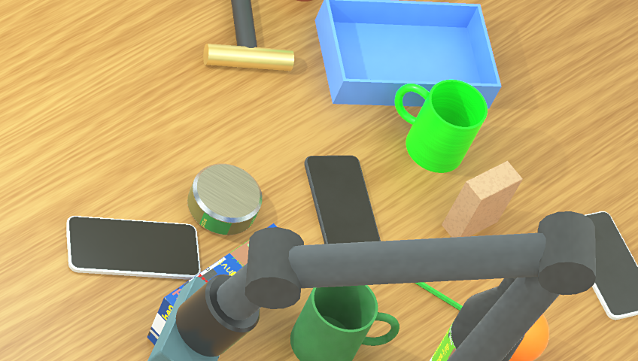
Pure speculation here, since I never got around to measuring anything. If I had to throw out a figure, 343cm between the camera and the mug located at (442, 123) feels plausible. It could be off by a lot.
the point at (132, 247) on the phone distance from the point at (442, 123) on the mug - 42cm
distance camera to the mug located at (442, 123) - 311cm
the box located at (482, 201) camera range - 305cm
